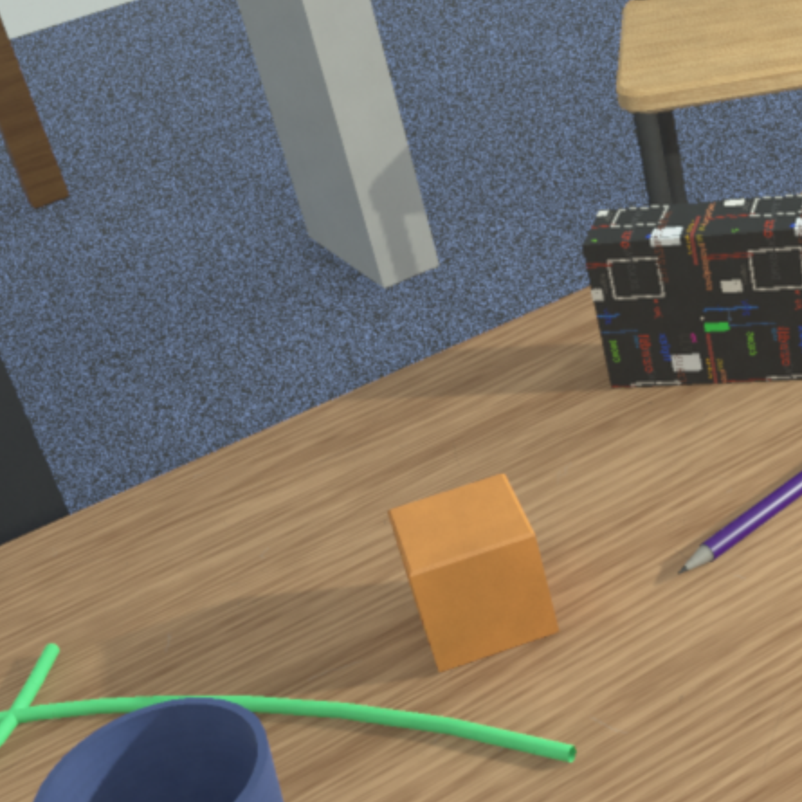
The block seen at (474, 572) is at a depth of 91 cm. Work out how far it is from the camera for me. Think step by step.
Distance from the camera = 91.0 cm, as given
So the depth is 91.0 cm.
